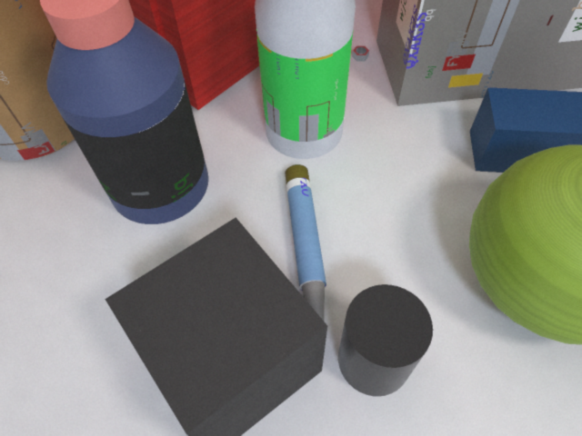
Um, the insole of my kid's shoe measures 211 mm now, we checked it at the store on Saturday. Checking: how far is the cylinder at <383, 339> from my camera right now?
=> ~180 mm
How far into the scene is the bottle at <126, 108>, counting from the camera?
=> ~194 mm
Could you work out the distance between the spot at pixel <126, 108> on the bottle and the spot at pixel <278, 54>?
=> ~74 mm
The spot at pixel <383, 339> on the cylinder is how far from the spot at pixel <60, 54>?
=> ~163 mm
